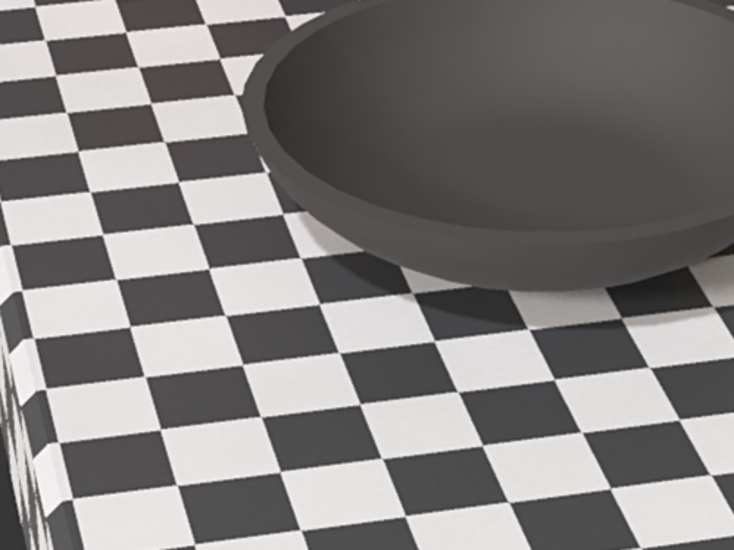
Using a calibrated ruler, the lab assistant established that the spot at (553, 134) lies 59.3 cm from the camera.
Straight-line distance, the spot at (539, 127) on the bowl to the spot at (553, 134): 0.4 cm.
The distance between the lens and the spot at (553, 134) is 59.3 cm.
